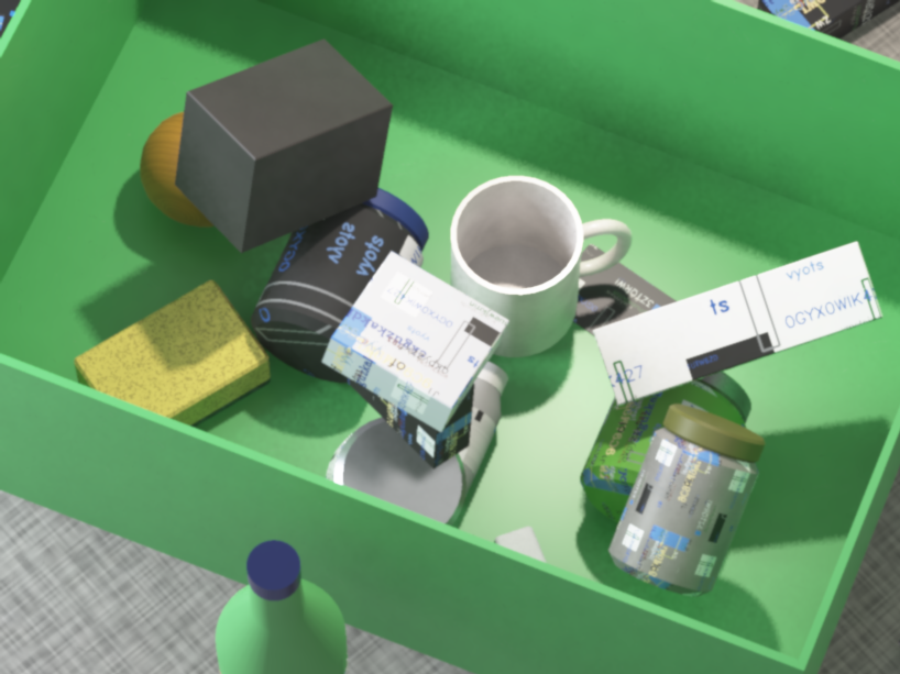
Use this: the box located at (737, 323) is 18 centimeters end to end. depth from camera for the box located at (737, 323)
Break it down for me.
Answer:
Actual size ~ 18.0 cm, as given
Opposite edges: (605, 368), (869, 280)
Size in pixels = sqrt((869 - 605)**2 + (368 - 280)**2) = 278 px
Focal length ~ 3730 px
Distance = focal length * actual size / size in pixels = 3730 * 18.0 / 278 = 241.5 cm
